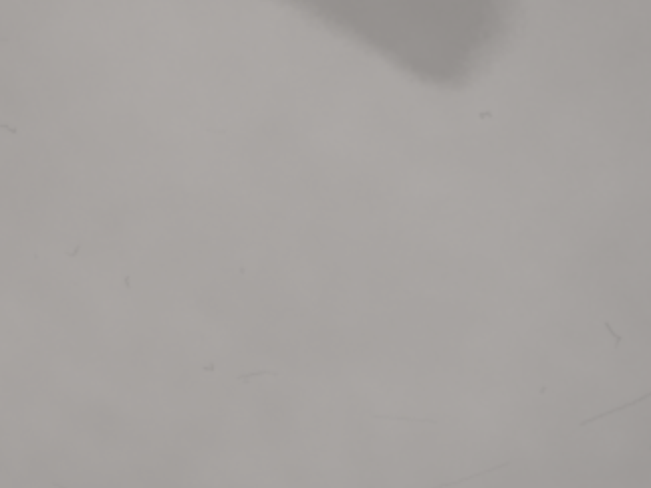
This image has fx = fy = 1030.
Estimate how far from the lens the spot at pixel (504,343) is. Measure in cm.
Around 20 cm

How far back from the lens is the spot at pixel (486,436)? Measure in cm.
Around 21.6 cm

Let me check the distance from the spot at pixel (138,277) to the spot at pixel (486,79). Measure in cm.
Around 9.1 cm

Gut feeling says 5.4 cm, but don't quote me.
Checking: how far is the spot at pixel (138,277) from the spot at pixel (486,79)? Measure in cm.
Around 9.1 cm

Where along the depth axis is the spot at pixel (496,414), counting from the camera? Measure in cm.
Around 21.1 cm

